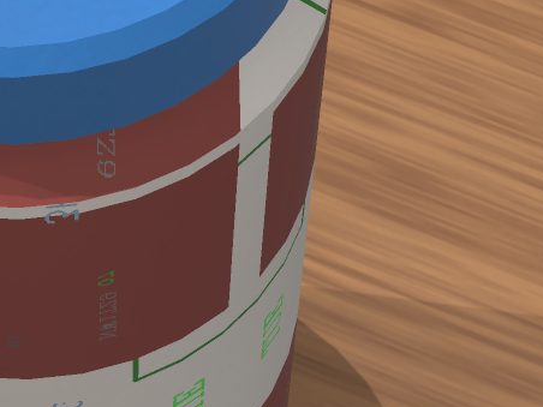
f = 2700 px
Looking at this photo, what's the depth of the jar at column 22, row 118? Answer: 25.3 centimeters
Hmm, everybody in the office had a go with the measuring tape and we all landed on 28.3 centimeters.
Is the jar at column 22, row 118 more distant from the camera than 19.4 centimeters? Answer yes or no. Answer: yes
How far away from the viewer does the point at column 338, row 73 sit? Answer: 46.4 centimeters
